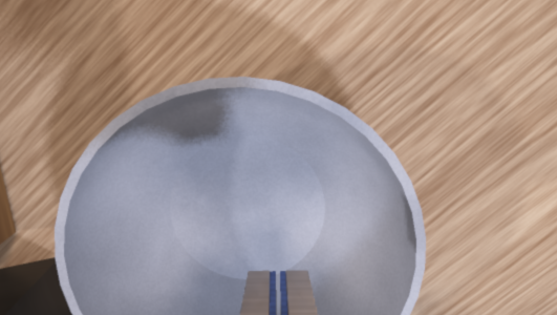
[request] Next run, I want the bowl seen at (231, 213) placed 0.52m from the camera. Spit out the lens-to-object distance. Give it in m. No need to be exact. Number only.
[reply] 0.17
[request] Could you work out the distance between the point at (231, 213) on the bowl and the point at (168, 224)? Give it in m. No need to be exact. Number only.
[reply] 0.03
